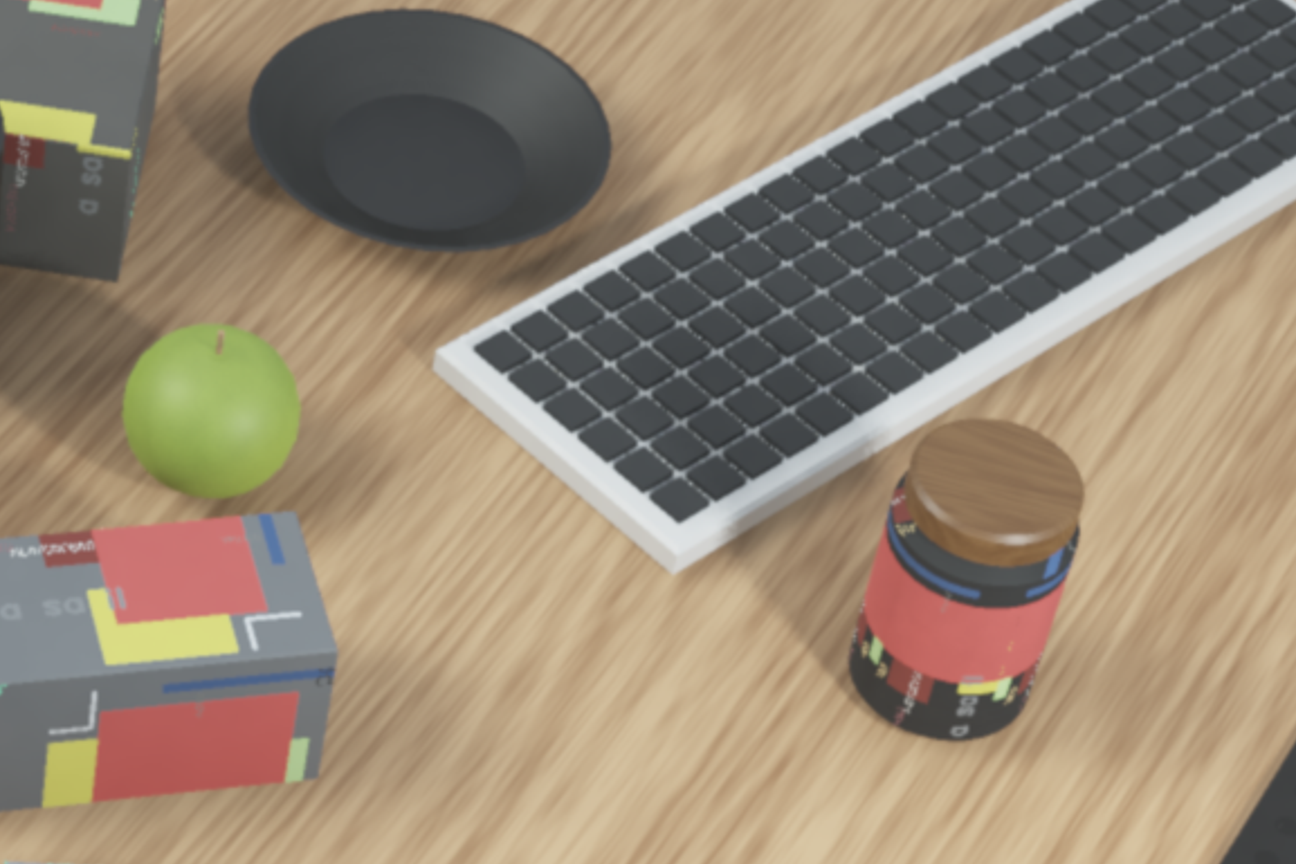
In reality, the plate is 0.14 m wide.
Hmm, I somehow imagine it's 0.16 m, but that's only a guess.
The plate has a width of 0.14 m.
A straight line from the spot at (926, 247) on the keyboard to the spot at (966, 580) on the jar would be 0.25 m long.
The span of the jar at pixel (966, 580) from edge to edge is 0.06 m.
